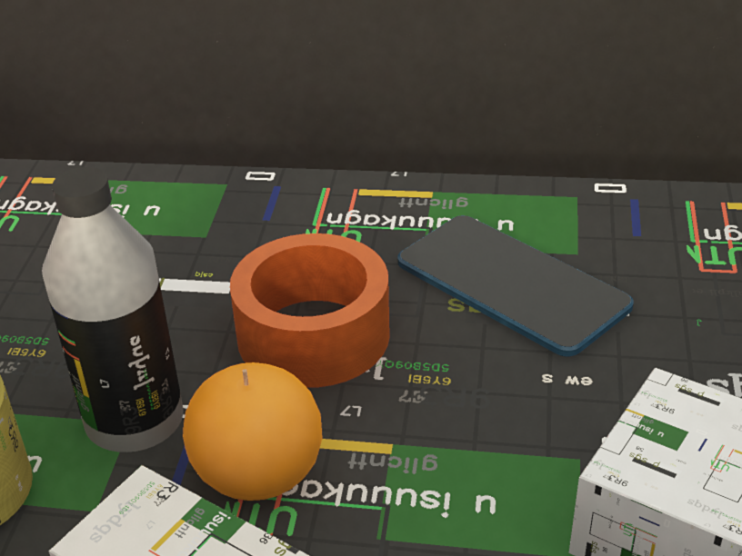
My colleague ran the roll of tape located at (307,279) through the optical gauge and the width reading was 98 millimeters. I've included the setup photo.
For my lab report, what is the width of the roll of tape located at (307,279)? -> 98 millimeters.
